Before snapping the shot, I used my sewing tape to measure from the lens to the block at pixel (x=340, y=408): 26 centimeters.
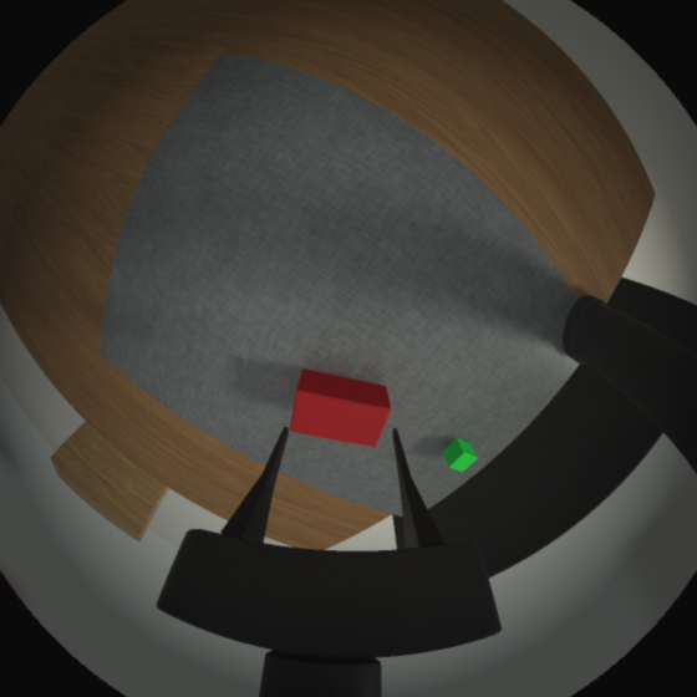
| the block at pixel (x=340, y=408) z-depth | 26 centimeters |
